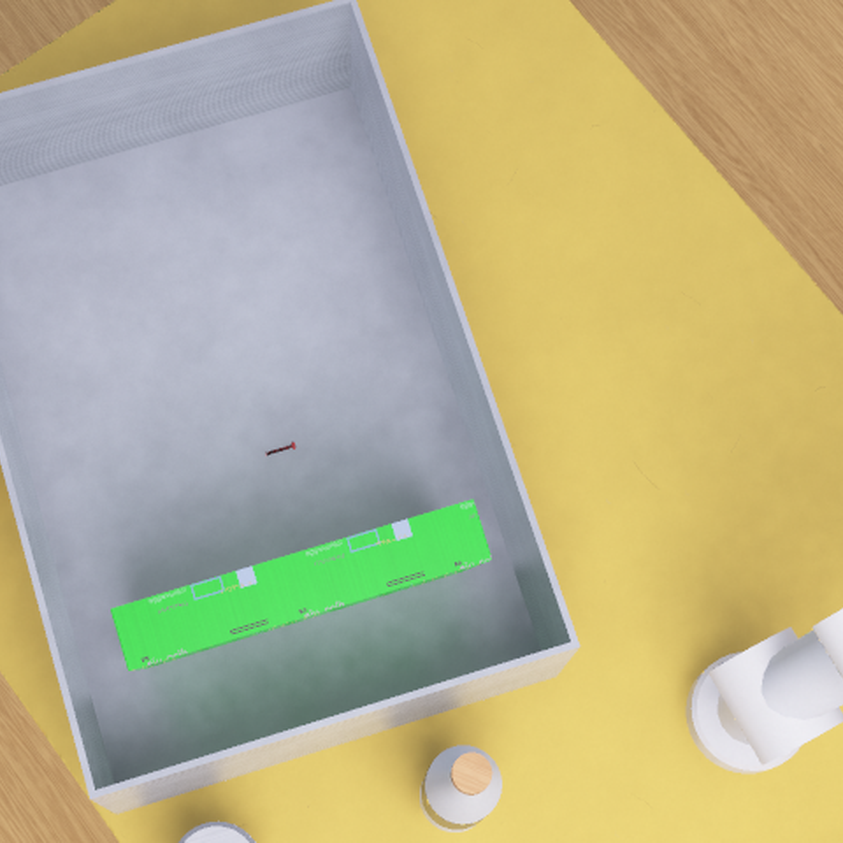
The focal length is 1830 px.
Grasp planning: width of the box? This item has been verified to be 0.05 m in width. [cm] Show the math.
True size = 5.0 cm (given)
So the width is 5.0 cm.
